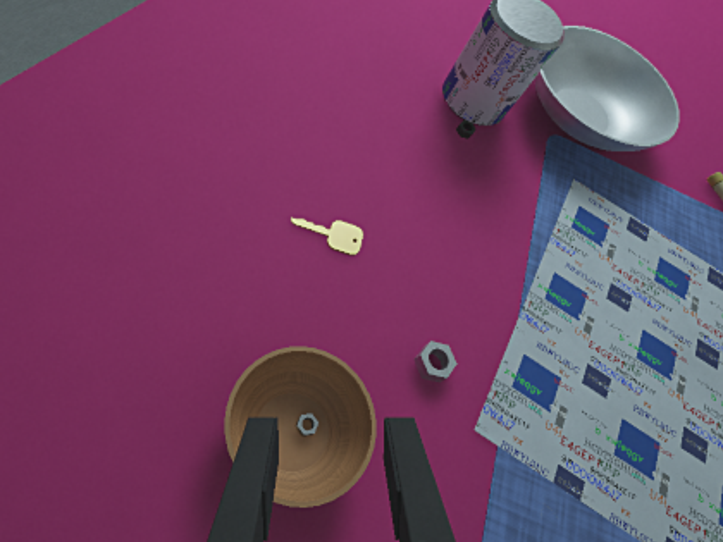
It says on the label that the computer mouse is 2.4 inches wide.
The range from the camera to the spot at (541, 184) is 21.6 inches.
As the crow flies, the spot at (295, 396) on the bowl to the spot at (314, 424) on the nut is 0.9 inches.
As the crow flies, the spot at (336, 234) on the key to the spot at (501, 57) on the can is 8.8 inches.
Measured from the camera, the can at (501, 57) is 19.1 inches away.
